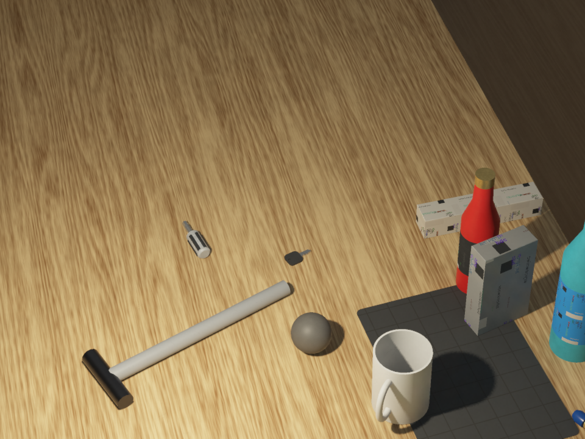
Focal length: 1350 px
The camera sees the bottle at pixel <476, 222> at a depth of 2.1 metres.
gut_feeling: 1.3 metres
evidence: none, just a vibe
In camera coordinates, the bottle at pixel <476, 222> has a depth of 2.1 metres.
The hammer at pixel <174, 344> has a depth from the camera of 2.1 metres.
